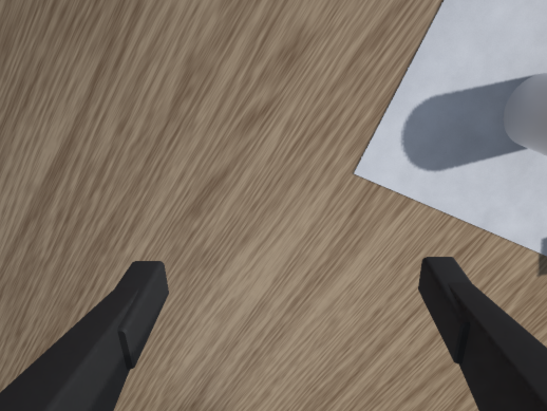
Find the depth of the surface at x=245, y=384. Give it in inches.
19.6 inches

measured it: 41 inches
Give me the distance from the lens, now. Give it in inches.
41 inches

